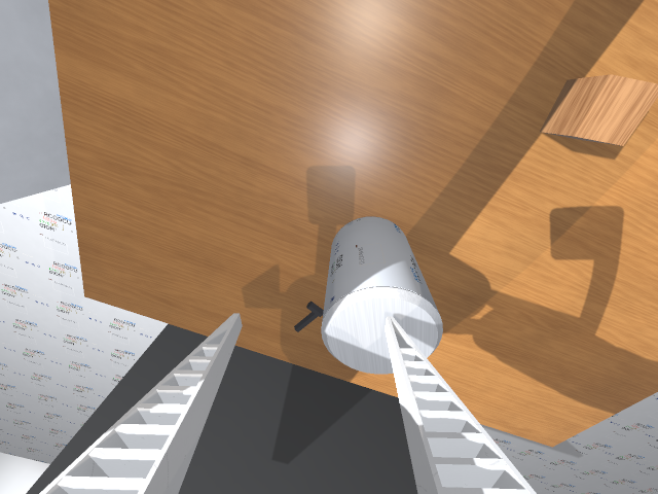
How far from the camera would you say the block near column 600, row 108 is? about 6 inches
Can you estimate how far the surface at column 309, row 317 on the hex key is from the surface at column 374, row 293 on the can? about 6.5 inches
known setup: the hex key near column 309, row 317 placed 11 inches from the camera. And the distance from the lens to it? 11 inches
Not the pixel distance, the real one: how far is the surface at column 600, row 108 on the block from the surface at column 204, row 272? about 13.2 inches
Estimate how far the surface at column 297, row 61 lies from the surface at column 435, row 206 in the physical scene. about 6 inches
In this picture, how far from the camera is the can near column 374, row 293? about 5.3 inches
